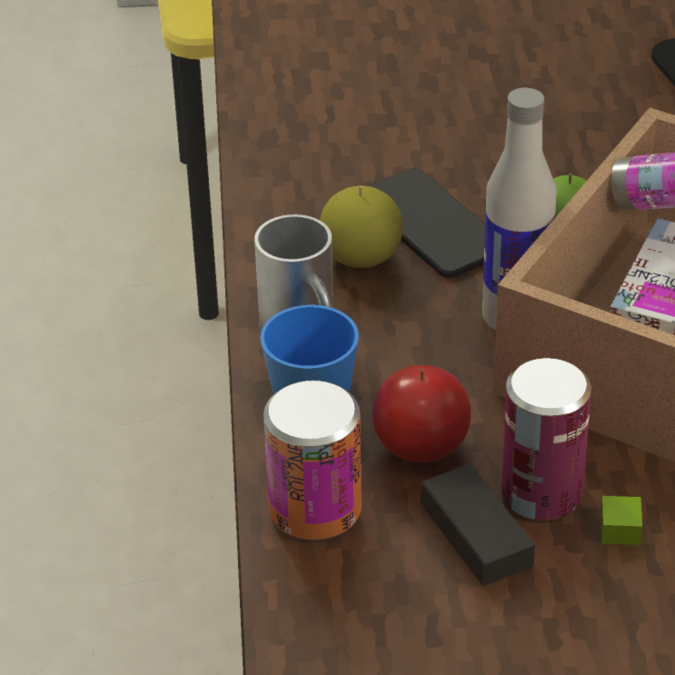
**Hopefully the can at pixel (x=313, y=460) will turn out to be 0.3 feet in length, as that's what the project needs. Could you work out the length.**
0.4 feet

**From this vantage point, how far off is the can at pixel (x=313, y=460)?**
5.1 feet

